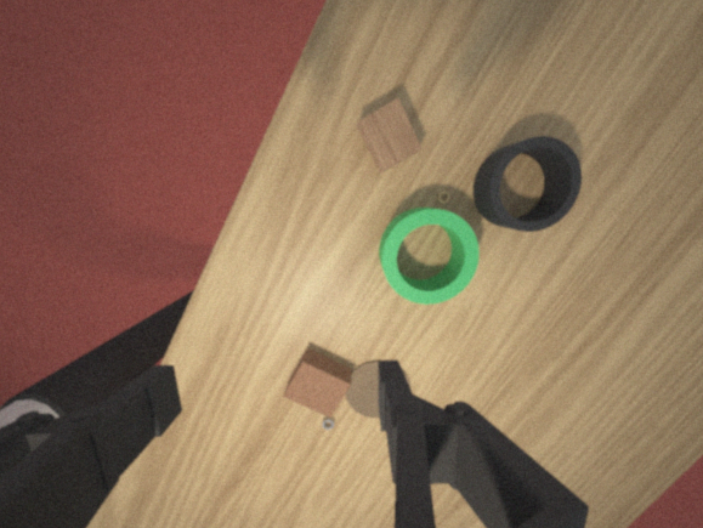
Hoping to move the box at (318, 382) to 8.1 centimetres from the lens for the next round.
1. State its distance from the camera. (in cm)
Roughly 37.8 centimeters.
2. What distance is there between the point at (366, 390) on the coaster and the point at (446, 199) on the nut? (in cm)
Roughly 27.9 centimeters.
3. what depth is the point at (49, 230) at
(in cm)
Roughly 129.1 centimeters.
